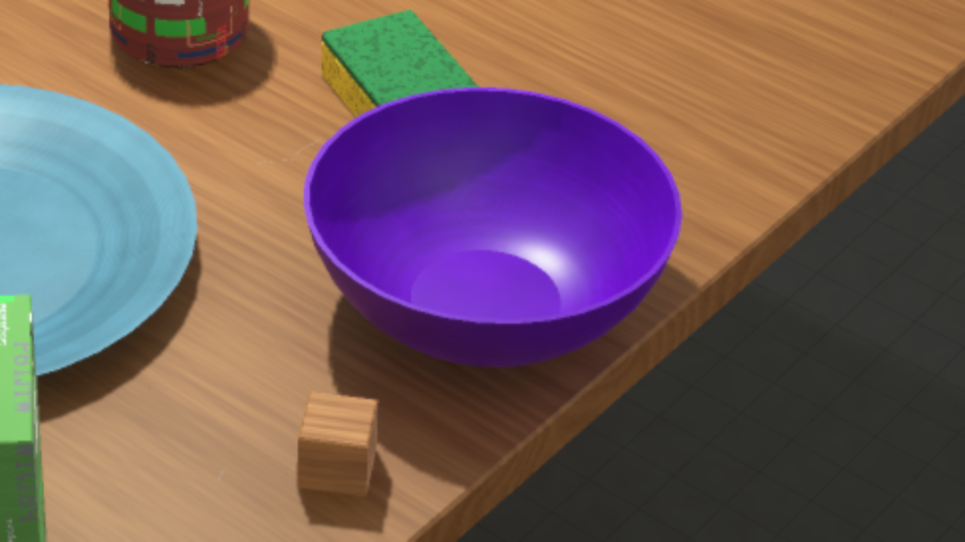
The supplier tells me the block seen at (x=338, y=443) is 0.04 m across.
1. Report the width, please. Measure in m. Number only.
0.04
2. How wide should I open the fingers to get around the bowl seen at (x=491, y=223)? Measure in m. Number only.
0.2
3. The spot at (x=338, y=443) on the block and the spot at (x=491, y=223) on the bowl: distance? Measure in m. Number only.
0.23
